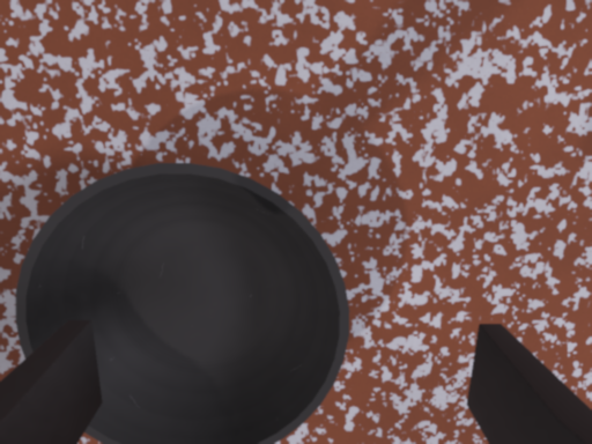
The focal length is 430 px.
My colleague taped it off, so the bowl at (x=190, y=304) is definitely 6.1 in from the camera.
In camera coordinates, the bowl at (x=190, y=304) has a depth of 6.1 in.
